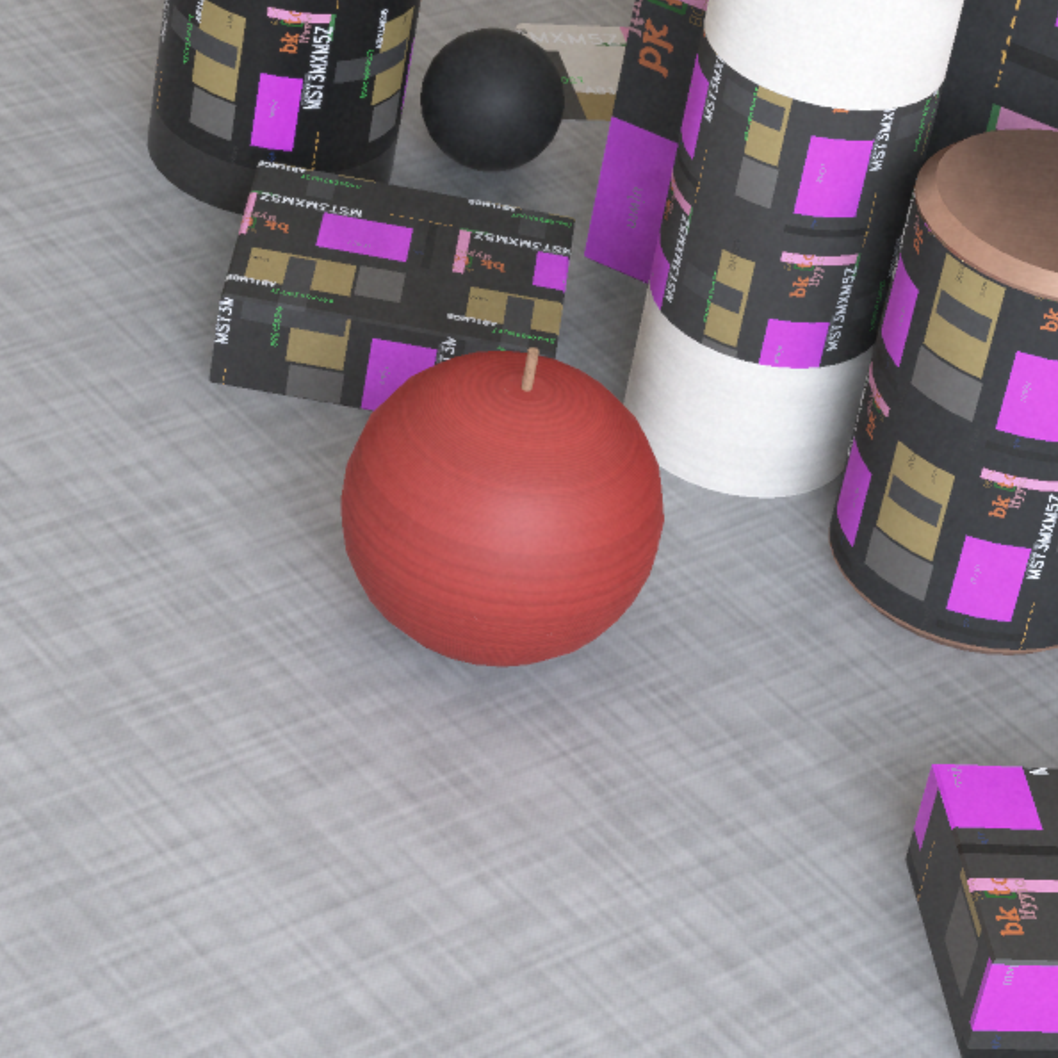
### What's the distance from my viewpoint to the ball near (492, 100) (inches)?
41.9 inches

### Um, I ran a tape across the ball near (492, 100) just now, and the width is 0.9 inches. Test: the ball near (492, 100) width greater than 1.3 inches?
no

